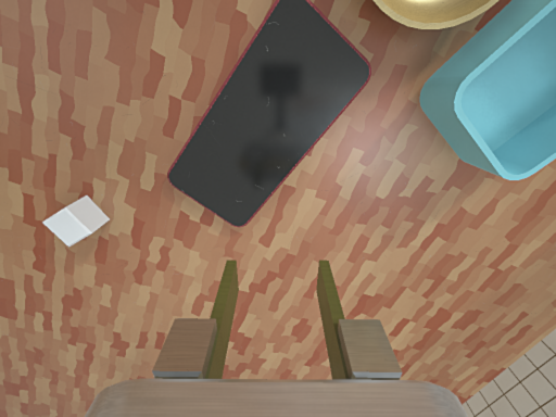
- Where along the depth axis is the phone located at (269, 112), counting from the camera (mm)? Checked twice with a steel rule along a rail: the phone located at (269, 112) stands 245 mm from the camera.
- 245 mm
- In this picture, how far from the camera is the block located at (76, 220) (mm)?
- 270 mm
